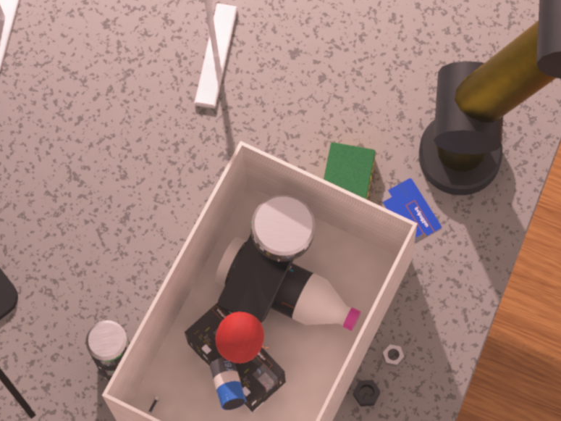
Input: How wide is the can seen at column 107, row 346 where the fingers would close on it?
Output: About 0.05 m
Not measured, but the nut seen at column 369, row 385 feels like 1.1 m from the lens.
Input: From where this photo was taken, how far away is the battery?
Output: About 2.27 m
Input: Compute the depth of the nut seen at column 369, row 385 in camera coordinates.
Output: About 2.37 m
